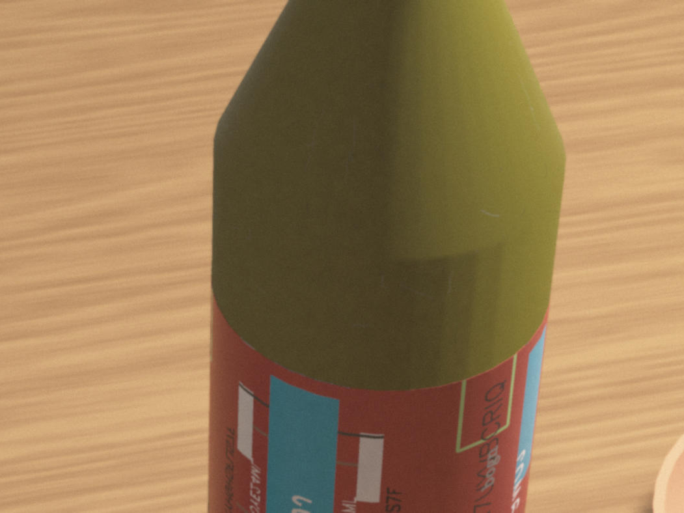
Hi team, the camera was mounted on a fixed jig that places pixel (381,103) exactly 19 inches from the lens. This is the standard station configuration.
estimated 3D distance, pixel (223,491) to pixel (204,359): 7 inches
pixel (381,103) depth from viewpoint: 19 inches
